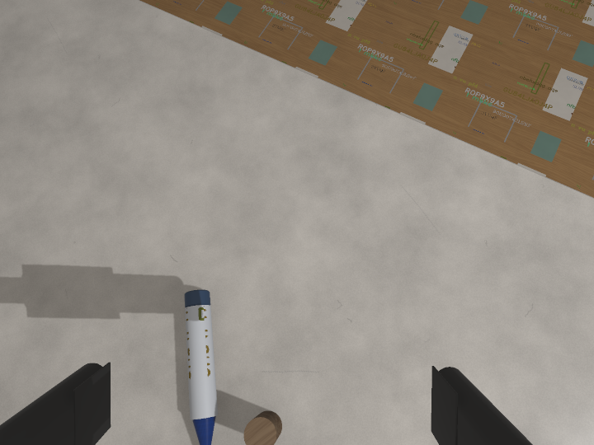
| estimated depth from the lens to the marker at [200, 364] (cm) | 28 |
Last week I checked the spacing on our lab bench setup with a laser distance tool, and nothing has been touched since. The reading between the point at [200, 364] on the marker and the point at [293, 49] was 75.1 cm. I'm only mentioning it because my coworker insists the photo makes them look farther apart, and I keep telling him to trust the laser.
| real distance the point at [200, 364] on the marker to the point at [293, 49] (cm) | 75.1 |
